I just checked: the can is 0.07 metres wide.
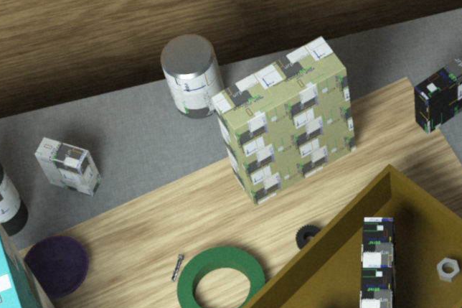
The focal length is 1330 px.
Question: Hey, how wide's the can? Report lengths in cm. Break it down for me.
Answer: Real span = 7.0 cm (given)
There's nothing to calculate: the width is 7.0 cm.
